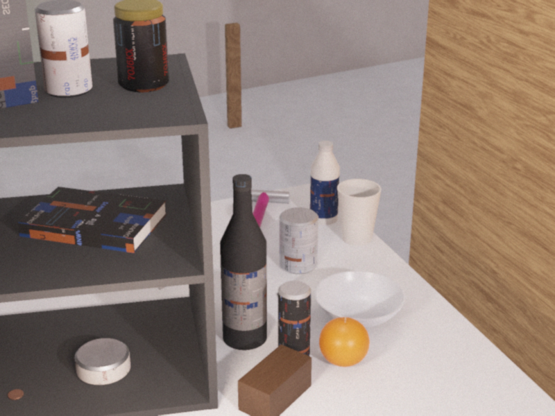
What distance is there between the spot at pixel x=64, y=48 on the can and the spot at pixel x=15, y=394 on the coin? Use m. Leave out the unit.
0.54
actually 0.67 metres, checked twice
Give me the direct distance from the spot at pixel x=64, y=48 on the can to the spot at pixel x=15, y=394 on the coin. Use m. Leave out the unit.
0.67
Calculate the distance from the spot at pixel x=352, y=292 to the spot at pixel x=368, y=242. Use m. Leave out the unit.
0.26
